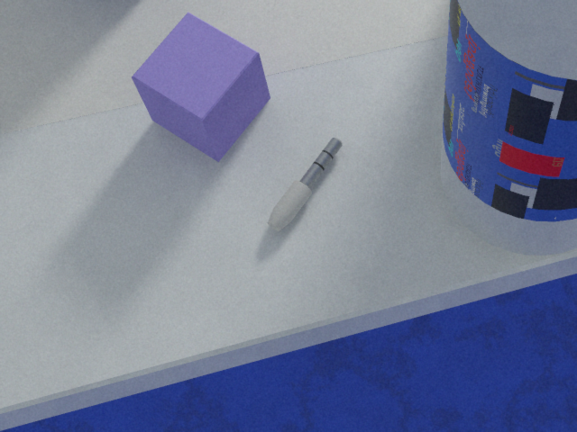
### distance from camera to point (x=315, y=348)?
~136.2 centimeters

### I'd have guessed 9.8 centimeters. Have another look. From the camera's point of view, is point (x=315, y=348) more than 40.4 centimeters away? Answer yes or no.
yes

